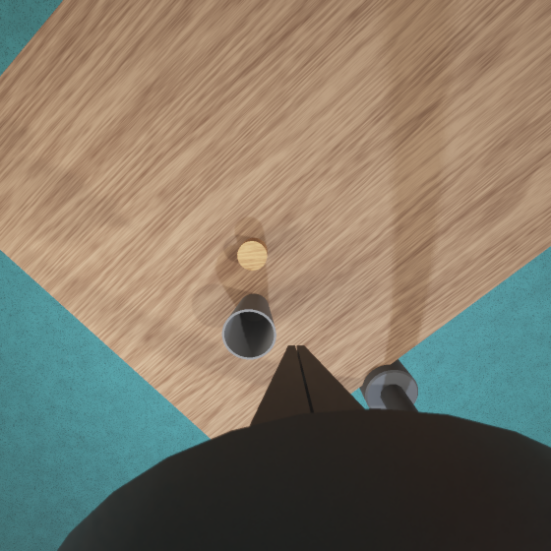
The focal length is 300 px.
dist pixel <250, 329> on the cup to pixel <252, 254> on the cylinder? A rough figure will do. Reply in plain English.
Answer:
Around 12 cm, point to point.
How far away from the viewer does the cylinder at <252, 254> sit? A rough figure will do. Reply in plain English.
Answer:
The depth is 42 cm.
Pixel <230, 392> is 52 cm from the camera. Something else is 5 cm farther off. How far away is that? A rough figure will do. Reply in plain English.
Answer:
That would be 57 cm.
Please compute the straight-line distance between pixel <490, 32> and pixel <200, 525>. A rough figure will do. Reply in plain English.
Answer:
58 cm
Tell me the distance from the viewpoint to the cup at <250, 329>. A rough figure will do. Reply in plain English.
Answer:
That's 46 cm.
